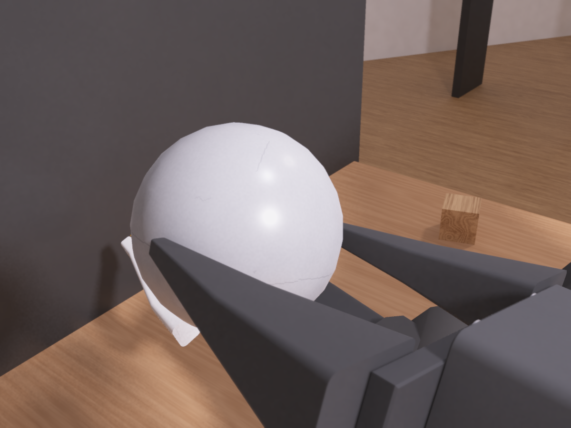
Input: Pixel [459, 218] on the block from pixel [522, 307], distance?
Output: The vector from pixel [459, 218] on the block to pixel [522, 307] has a length of 539 millimetres.
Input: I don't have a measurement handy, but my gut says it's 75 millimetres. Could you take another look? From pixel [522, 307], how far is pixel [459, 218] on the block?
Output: Pixel [459, 218] on the block and pixel [522, 307] are 539 millimetres apart.
